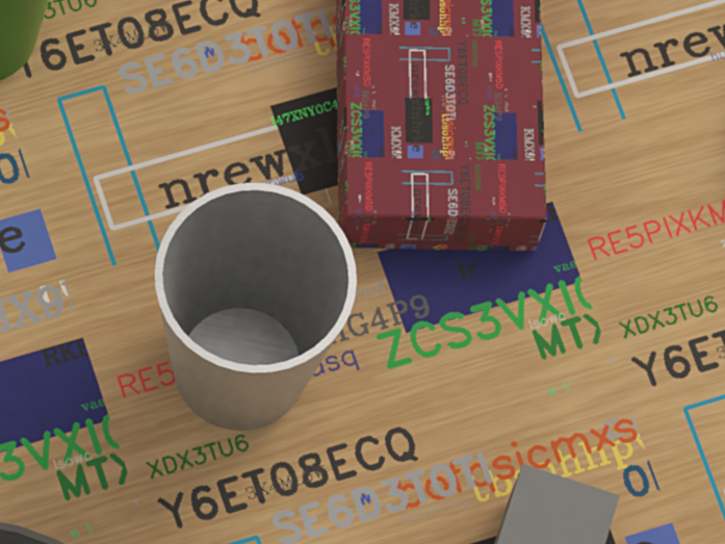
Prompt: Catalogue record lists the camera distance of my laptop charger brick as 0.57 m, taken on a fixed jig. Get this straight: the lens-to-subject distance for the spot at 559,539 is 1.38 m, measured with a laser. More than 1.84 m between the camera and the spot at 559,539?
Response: No

